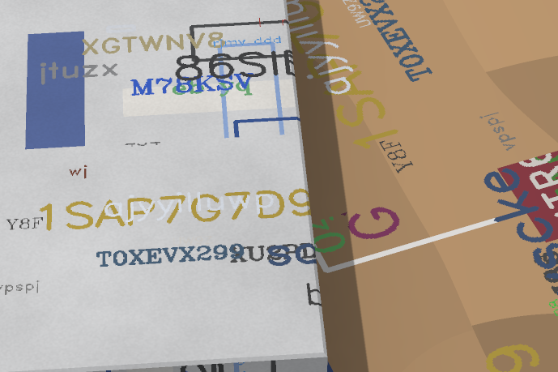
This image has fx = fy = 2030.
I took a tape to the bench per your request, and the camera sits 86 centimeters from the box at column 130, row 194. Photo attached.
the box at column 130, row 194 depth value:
86 centimeters
